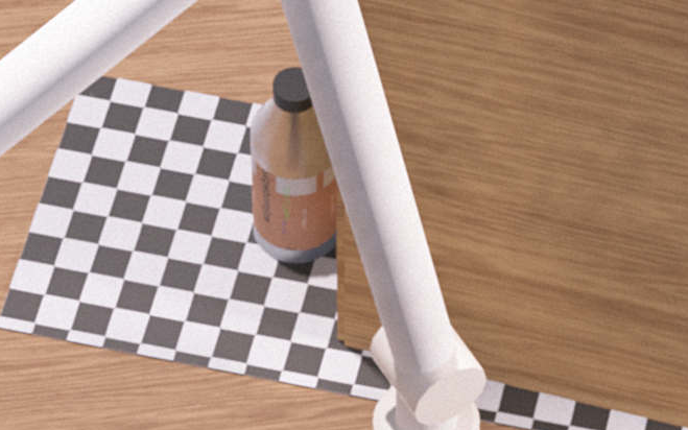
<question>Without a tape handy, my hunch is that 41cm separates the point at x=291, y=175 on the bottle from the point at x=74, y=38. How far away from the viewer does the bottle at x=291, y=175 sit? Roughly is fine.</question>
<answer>296cm</answer>
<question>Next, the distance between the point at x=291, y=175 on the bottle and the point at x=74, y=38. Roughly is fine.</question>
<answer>57cm</answer>
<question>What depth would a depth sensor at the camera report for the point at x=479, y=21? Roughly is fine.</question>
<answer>267cm</answer>
